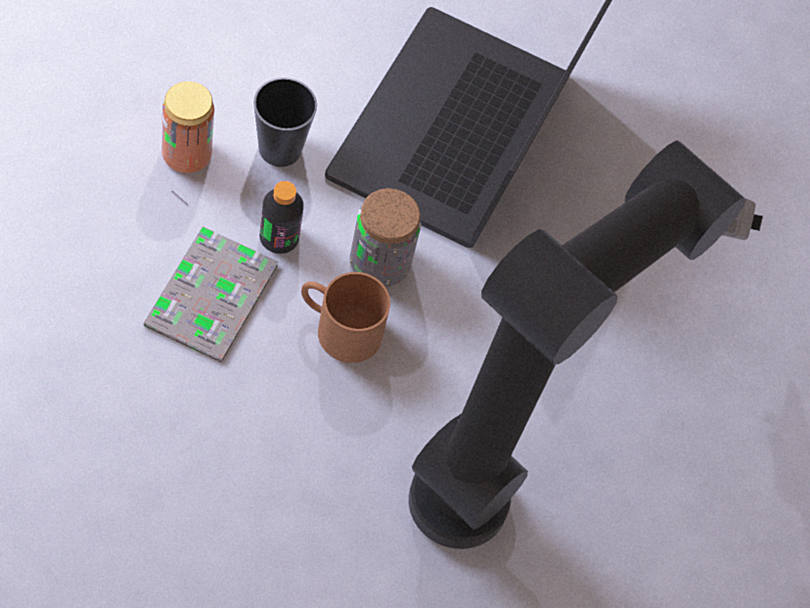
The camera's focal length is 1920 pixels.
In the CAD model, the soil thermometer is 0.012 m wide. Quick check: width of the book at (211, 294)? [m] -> 0.12 m
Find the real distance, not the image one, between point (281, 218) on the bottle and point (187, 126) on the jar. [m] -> 0.18 m
